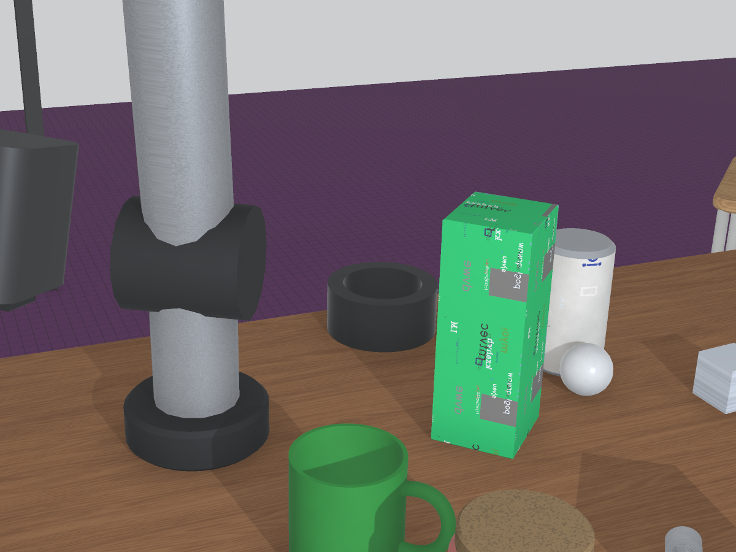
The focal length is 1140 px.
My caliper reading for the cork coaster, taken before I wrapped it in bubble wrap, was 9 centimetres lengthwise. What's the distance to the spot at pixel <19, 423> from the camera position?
Roughly 92.8 centimetres.
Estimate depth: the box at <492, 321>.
Depth: 86 centimetres.
